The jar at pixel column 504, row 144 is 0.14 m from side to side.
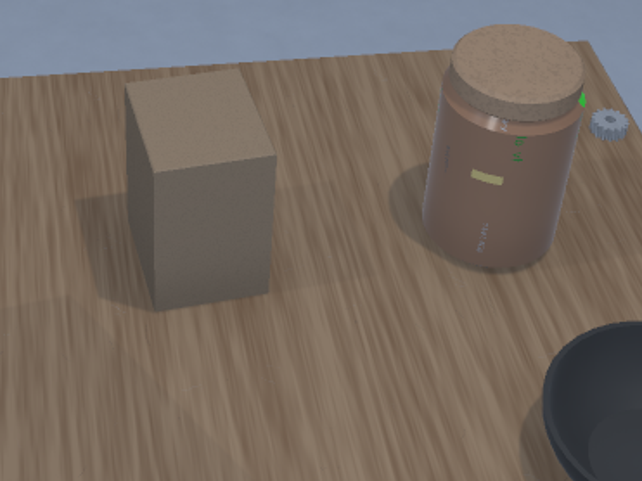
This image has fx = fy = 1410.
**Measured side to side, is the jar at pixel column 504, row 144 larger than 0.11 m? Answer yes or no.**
Yes

